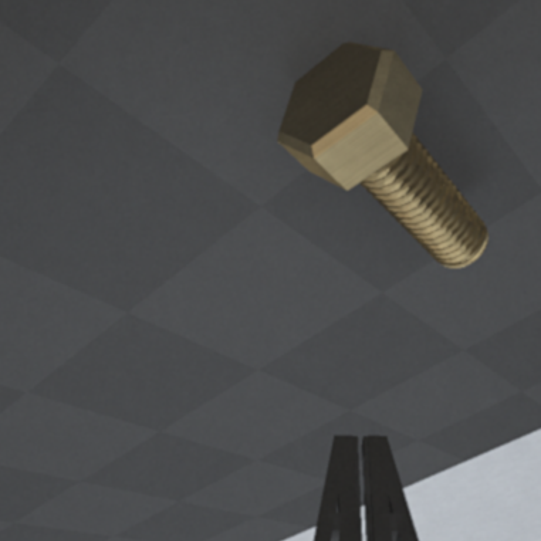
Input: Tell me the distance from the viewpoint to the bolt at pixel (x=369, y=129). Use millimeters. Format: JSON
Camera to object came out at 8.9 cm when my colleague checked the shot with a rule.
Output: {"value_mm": 89}
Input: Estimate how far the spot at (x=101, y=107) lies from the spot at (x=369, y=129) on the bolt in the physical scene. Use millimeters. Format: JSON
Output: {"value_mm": 48}
